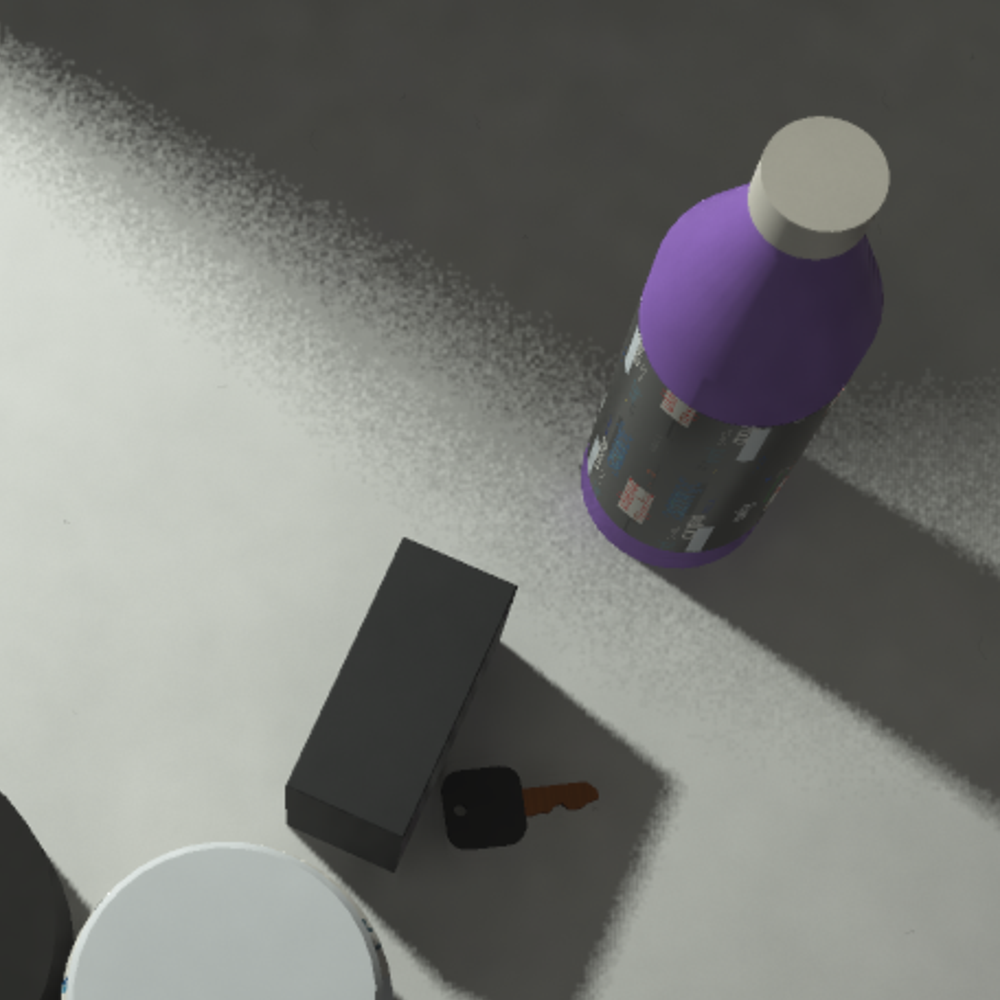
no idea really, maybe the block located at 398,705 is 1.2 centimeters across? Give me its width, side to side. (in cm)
Looks like 3.8 centimeters.
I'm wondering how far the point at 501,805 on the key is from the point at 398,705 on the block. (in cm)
roughly 6.3 centimeters
